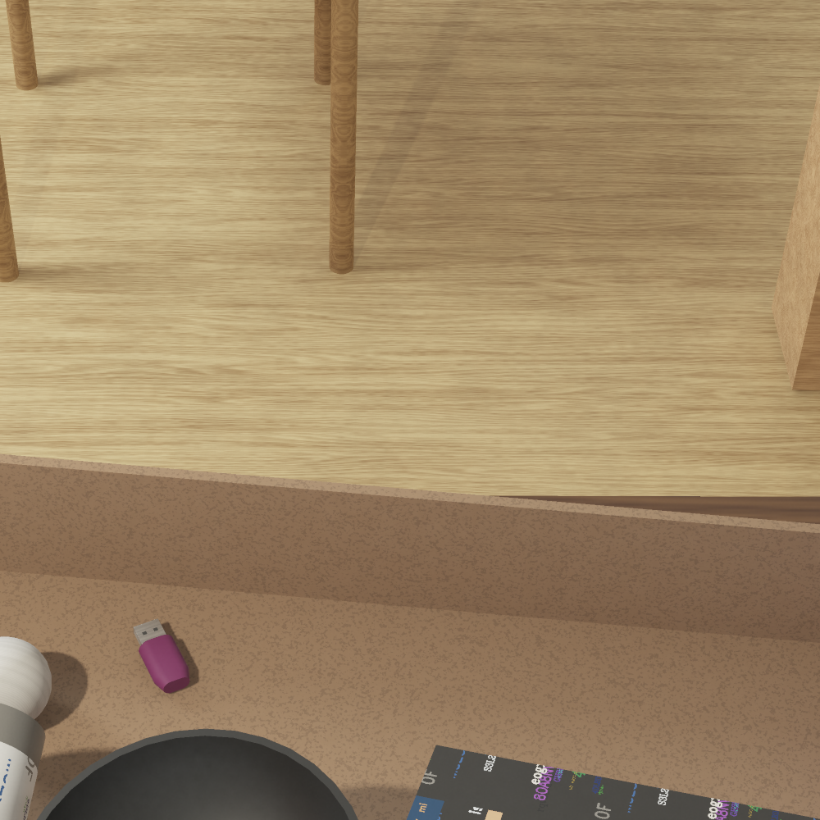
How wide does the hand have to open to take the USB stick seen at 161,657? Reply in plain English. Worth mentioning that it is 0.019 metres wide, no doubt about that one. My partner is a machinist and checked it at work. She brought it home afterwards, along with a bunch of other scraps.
0.019 metres
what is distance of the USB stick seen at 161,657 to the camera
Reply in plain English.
1.051 metres.
